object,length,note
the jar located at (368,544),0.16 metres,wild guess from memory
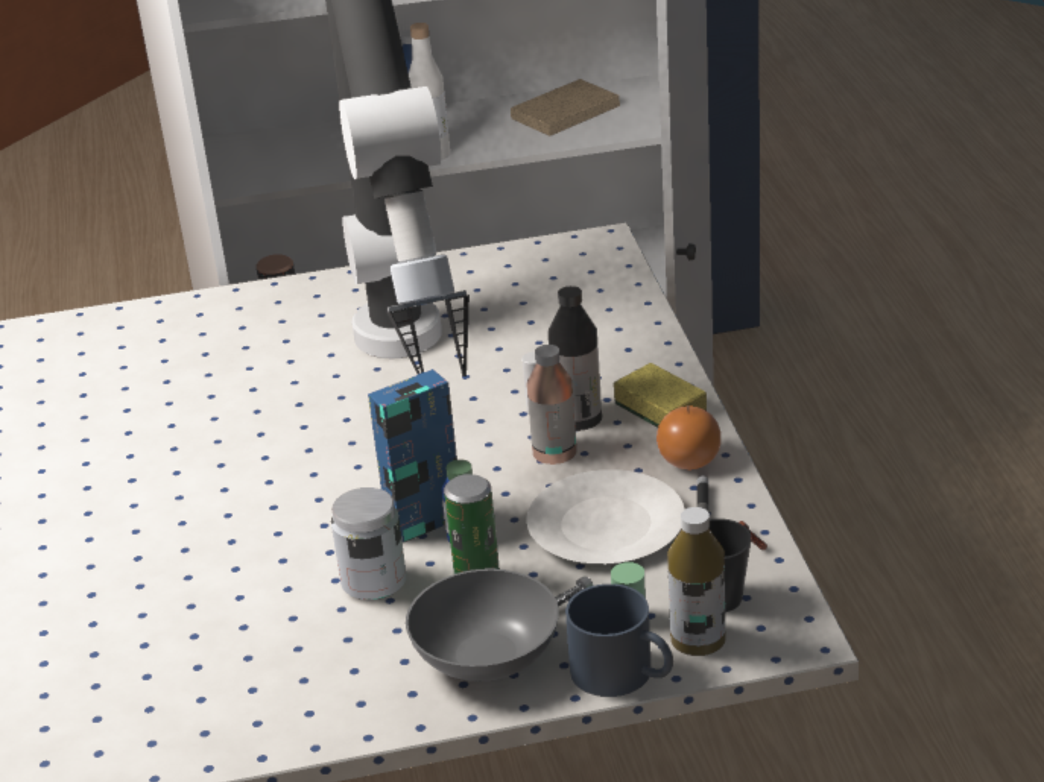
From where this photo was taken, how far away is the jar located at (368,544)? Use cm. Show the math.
True size ≈ 12.9 cm
Edges: (360, 487), (376, 599)
Apparent size = sqrt((376 - 360)^2 + (599 - 487)^2) = 113 px
Focal length ≈ 2000 px
Distance = focal length * true size / apparent size = 2000 * 12.9 / 113 = 228.3 cm
